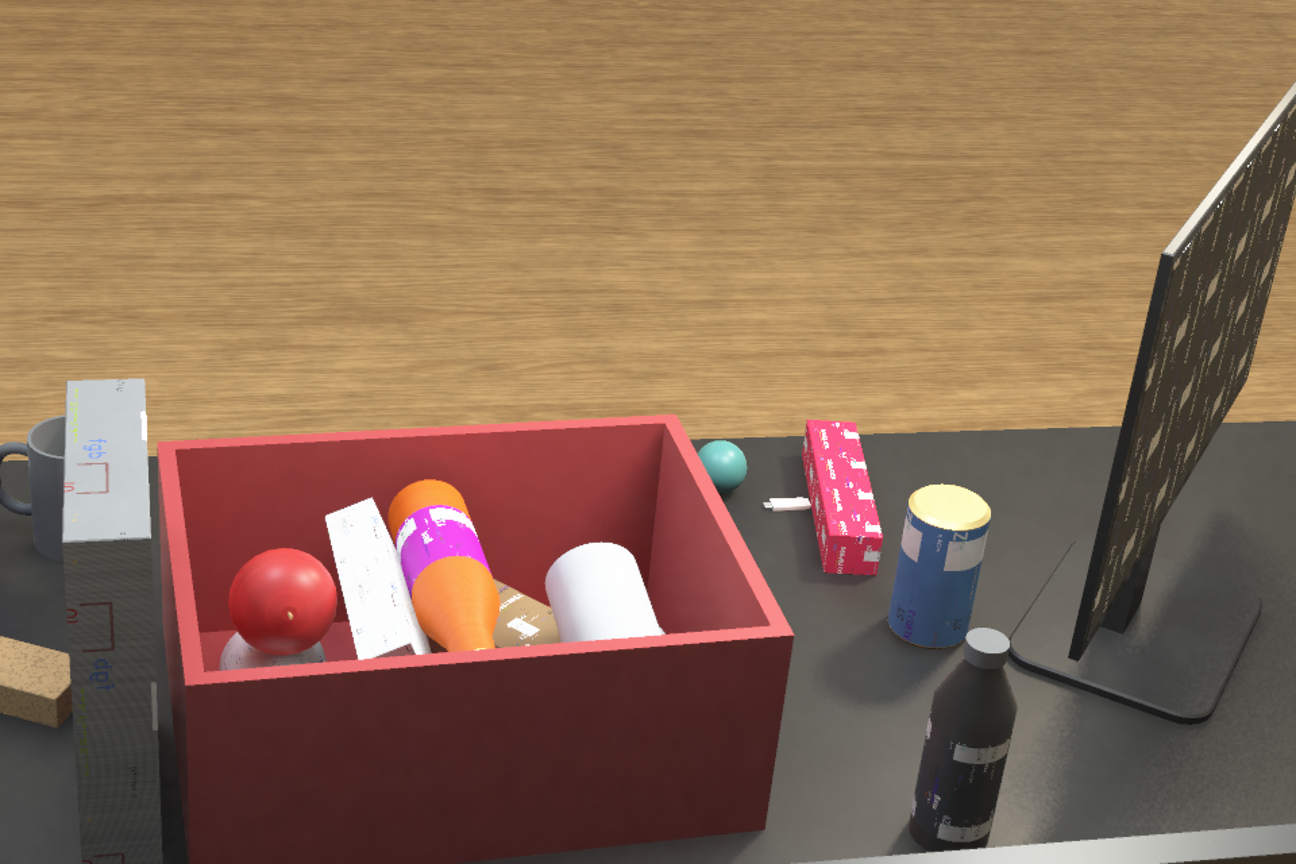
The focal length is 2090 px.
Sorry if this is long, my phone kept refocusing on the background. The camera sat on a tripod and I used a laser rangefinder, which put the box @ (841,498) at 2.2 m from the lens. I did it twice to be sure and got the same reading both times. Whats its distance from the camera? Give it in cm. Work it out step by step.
Depth = 220.0 cm (as stated)
So the depth is 220.0 cm.
